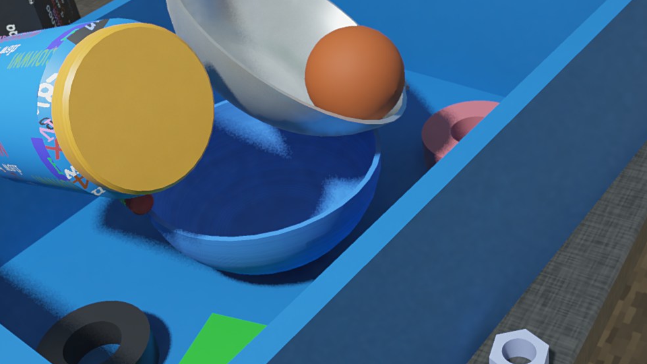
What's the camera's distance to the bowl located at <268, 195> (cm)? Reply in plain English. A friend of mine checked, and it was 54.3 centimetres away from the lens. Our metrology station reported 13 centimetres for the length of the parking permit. Along the camera's viewing axis, the bowl located at <268, 195> is 54.3 cm out.
